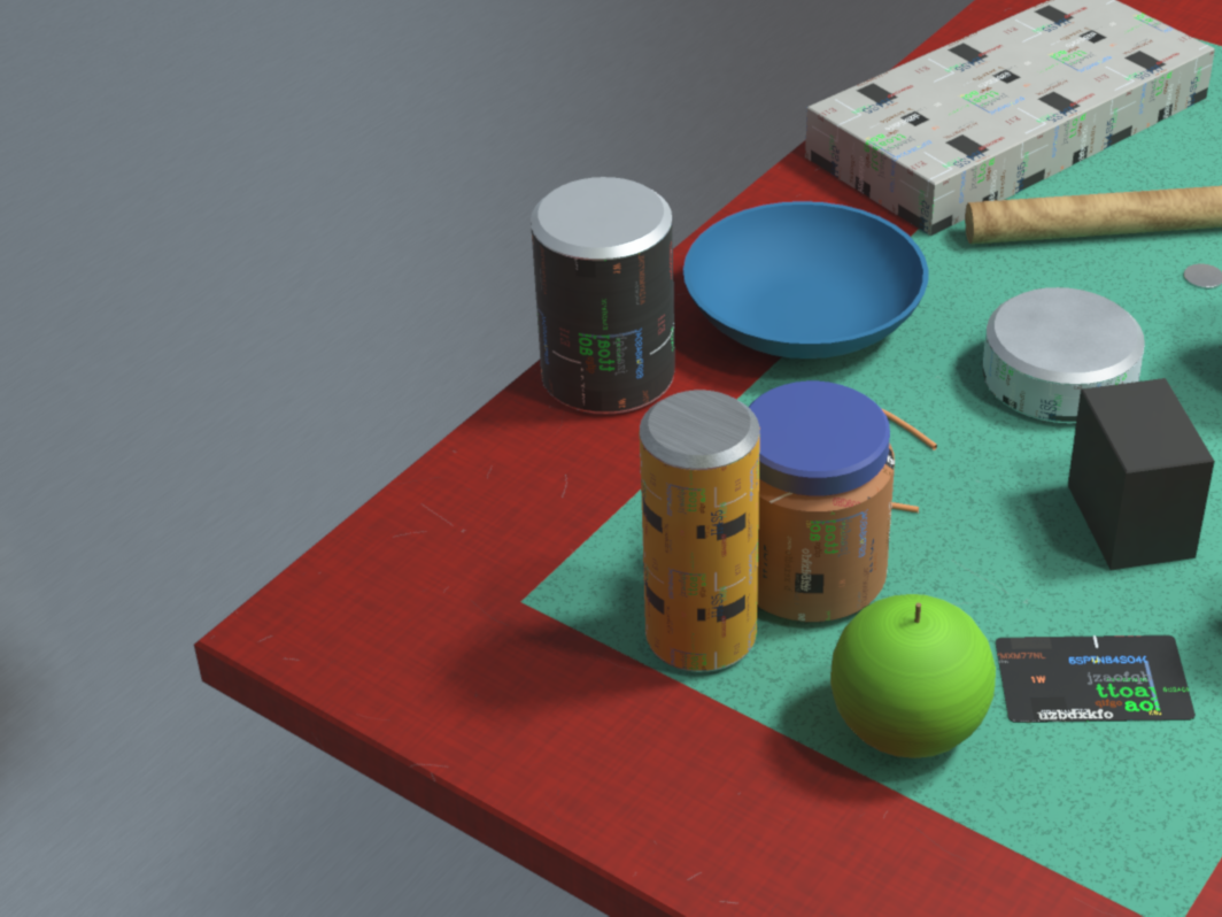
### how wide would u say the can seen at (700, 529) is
It's about 52 millimetres across.

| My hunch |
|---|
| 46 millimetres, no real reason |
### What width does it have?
I'd estimate 52 millimetres.

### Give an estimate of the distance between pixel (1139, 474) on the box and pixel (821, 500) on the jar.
About 159 millimetres.

